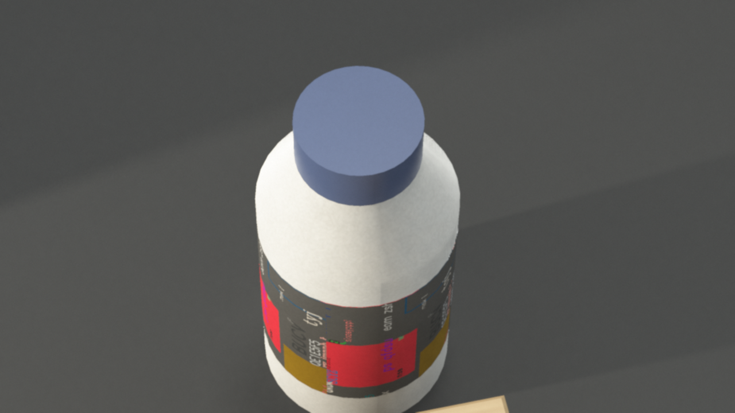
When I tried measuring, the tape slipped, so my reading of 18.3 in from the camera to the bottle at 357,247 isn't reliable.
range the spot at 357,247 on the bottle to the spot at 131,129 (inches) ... 5.4
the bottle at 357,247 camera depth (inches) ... 19.6
